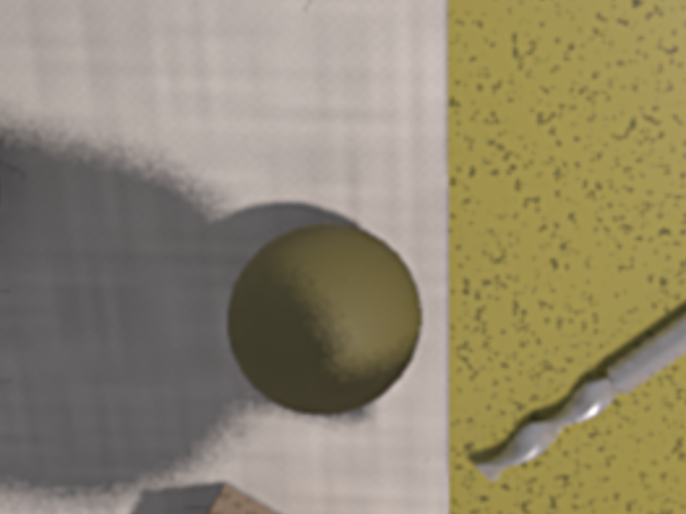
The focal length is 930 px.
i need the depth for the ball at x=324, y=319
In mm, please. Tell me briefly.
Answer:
About 179 mm from the camera.
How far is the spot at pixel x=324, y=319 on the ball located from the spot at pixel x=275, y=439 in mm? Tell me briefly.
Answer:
Roughly 67 mm.
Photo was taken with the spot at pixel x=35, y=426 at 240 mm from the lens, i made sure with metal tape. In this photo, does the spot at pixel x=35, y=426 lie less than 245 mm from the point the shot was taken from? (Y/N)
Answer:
Y
